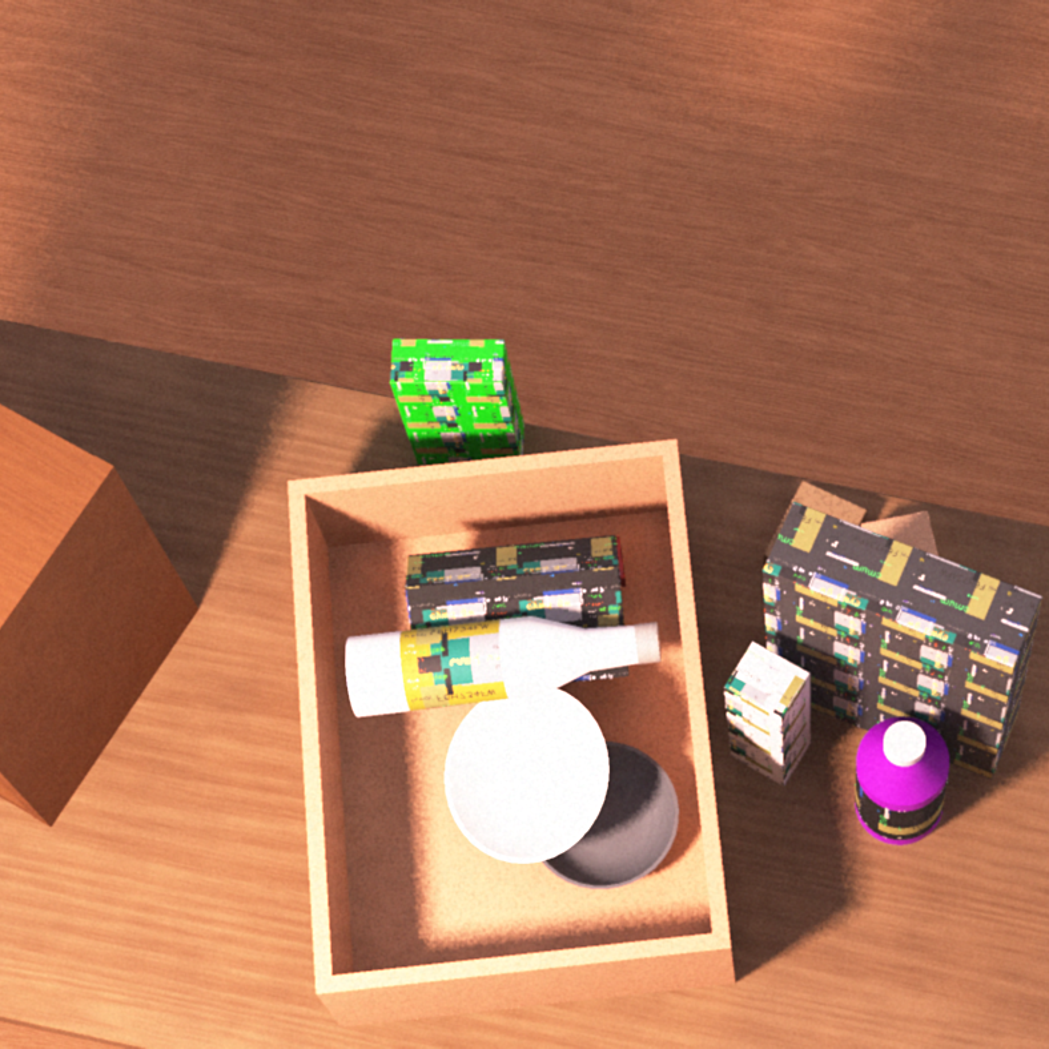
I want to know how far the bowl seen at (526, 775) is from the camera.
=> 2.27 m.
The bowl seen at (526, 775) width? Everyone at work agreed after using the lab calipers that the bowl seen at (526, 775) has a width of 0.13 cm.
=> I think there's been a mix-up: it looks like 0.13 m, not 0.13 cm.
